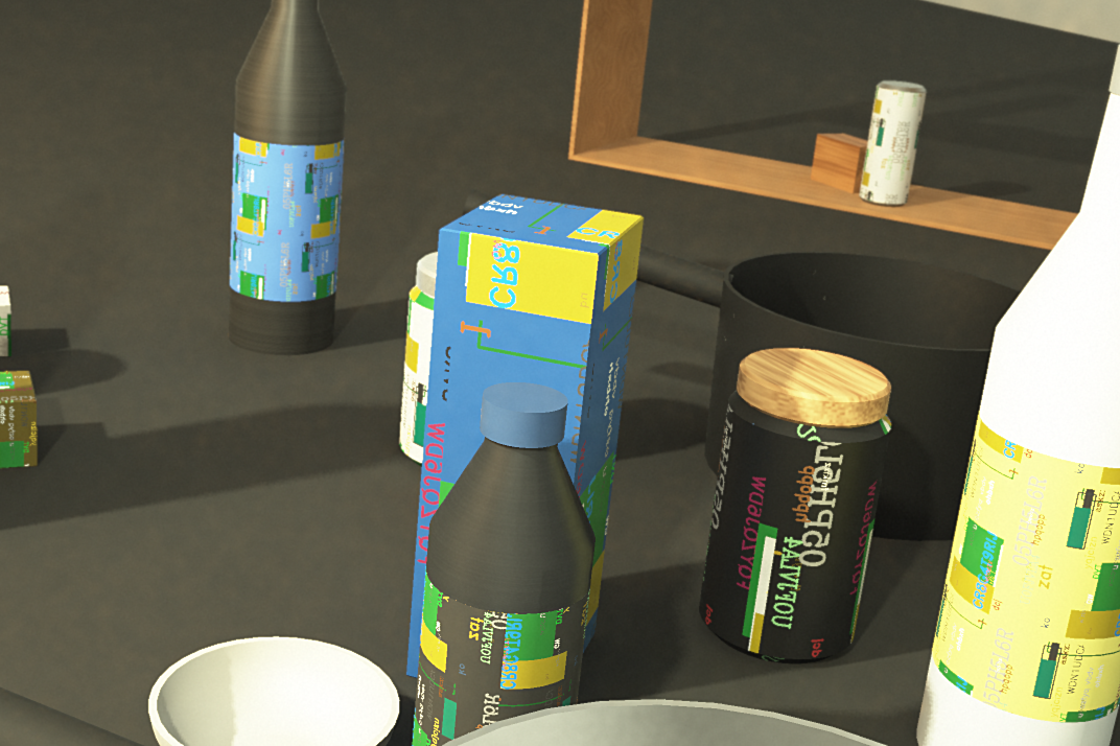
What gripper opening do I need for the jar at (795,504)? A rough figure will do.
7 cm
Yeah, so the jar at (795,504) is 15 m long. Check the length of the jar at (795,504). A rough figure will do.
Roughly 15 cm. The 15 m figure must have the wrong number or unit.
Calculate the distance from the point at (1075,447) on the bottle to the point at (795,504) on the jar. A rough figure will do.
14 cm
